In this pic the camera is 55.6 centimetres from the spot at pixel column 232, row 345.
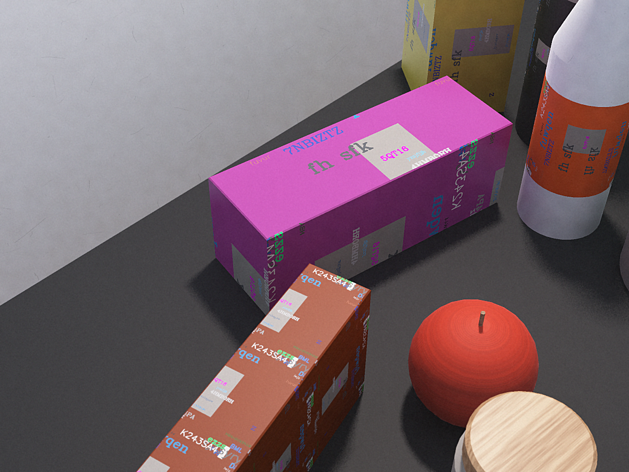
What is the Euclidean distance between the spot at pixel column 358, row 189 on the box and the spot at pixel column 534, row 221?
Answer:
About 14.1 centimetres.
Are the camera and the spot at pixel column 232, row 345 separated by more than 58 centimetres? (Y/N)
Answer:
N.
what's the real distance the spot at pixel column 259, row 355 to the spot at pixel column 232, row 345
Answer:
About 11.7 centimetres.
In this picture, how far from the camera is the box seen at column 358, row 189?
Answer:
About 55.2 centimetres.
